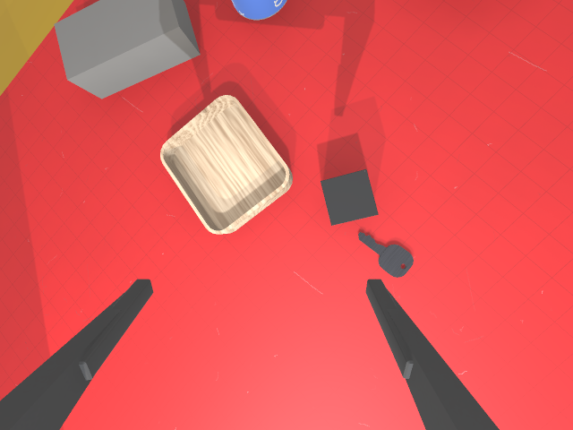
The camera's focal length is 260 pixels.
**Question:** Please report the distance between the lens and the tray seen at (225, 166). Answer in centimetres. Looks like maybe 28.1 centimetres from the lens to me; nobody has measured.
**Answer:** About 22.1 centimetres.

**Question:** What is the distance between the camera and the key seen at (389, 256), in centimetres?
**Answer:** About 19.5 centimetres.

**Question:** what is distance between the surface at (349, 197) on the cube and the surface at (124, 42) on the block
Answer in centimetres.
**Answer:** About 22 centimetres.

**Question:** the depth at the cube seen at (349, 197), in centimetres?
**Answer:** About 17.4 centimetres.

